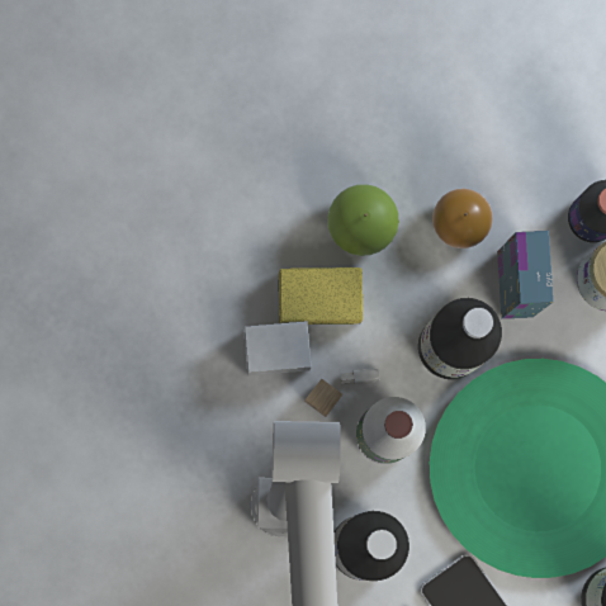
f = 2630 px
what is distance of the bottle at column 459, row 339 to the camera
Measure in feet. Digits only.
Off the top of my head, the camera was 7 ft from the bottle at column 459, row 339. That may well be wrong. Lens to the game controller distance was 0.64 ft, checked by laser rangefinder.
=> 9.2
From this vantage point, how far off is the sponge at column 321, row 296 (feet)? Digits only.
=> 9.9
